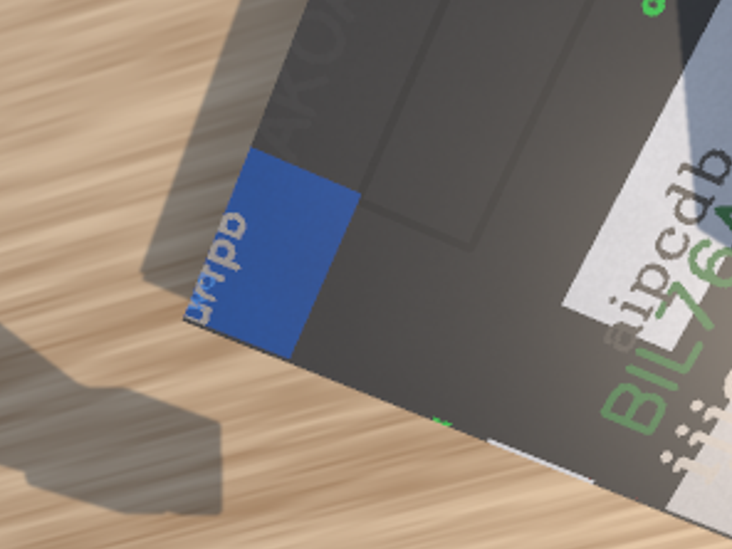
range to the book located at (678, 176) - 5.9 in
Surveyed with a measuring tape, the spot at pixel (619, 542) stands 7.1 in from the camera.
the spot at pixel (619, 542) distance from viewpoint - 7.1 in
